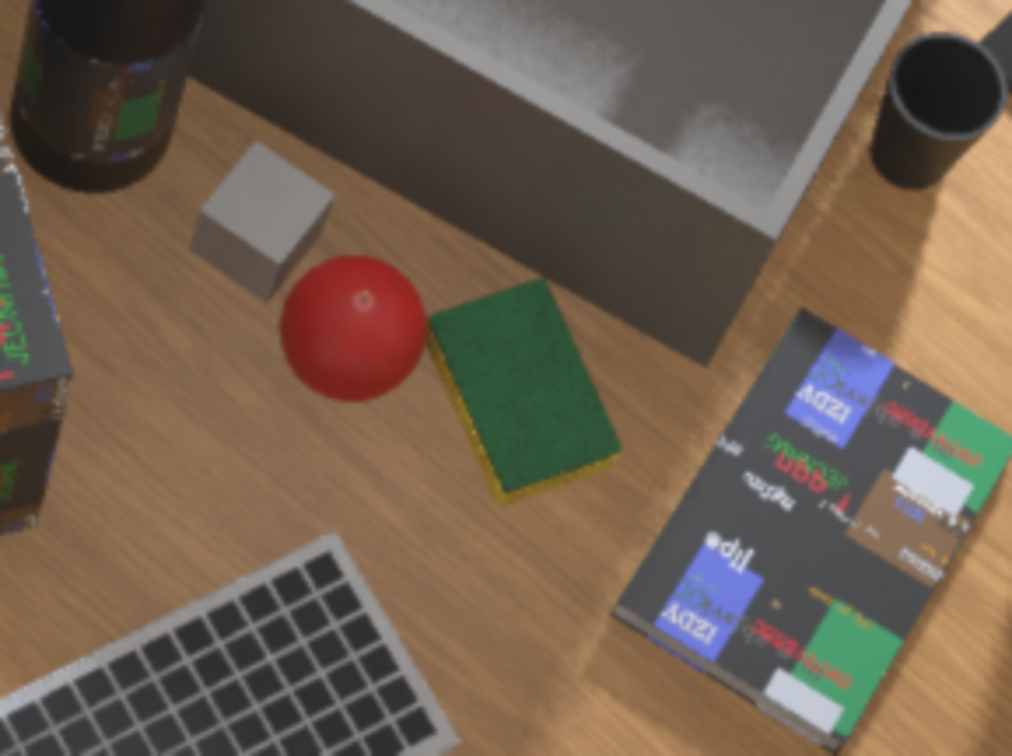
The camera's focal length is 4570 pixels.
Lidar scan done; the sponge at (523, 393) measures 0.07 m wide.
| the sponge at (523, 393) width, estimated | 0.07 m |
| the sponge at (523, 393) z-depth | 2.35 m |
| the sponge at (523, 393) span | 0.11 m |
